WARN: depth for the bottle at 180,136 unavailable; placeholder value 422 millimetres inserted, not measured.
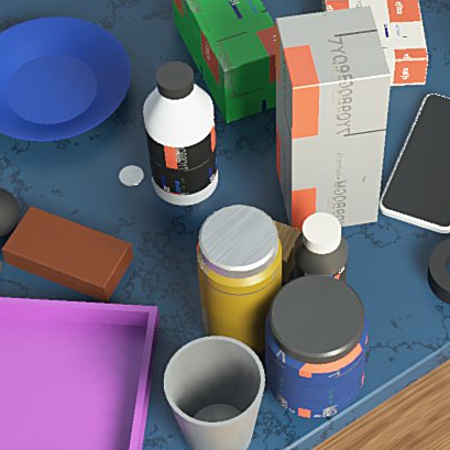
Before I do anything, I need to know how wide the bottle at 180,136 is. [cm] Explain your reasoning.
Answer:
Distance ≈ 112.2 cm
Opposite edges: (146, 136), (214, 130)
Size in the image = √((214 - 146)² + (136 - 130)²) = 68 px
Focal length ≈ 1360 px
Physical size = distance × size in the image / focal length = 112.2 × 68 / 1360 = 5.6 cm
